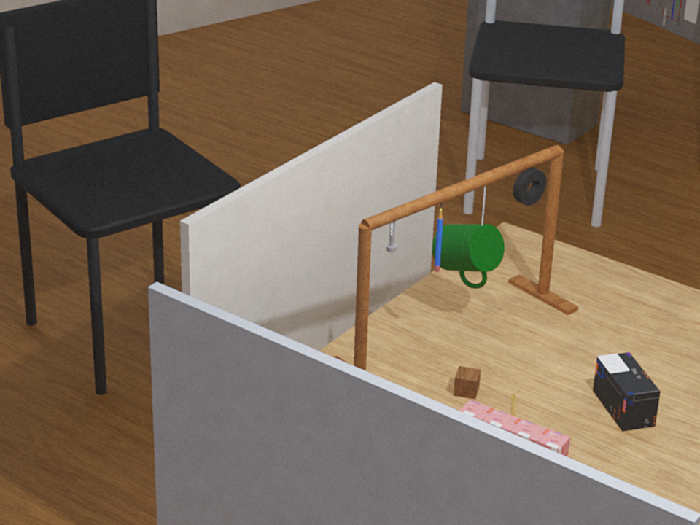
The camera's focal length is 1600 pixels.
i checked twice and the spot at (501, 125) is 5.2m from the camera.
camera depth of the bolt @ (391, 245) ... 2.71m.
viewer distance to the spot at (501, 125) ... 5.2m.
